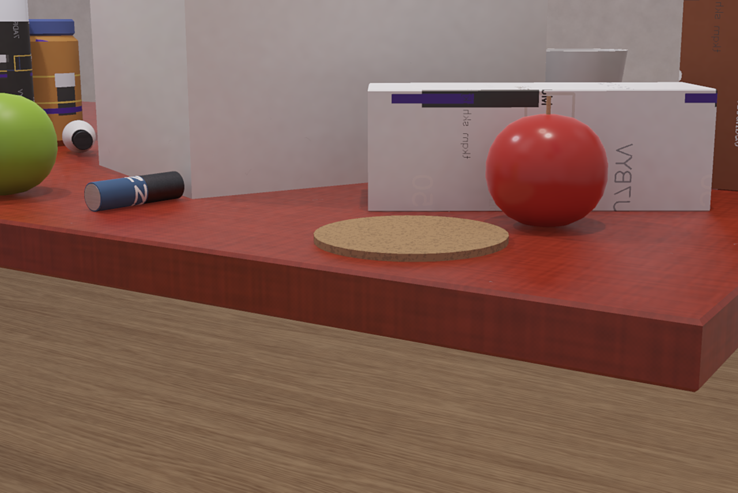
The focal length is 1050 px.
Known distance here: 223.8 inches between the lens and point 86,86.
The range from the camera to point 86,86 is 223.8 inches.
